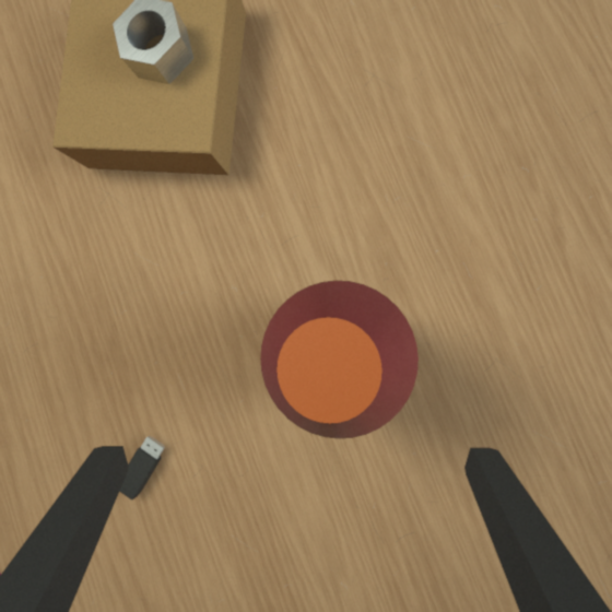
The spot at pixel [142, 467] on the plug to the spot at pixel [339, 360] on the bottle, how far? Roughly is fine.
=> roughly 9 inches
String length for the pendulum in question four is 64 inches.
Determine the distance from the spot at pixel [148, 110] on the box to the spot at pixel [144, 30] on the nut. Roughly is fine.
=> About 2 inches.
